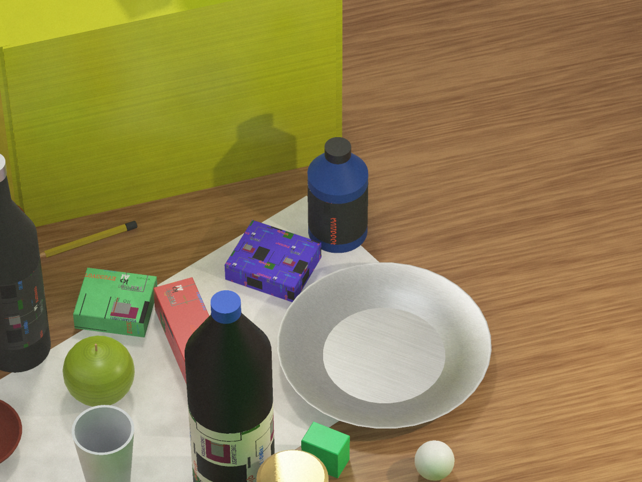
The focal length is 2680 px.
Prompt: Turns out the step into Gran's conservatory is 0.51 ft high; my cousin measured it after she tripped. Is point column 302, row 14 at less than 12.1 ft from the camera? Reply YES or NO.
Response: YES

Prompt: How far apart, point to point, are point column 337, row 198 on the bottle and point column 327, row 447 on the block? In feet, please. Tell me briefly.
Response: That's roughly 1 ft.

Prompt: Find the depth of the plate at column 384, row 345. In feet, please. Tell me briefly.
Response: 9.8 ft.

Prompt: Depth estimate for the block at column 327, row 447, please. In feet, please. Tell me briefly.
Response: The block at column 327, row 447 sits about 9.4 ft away.

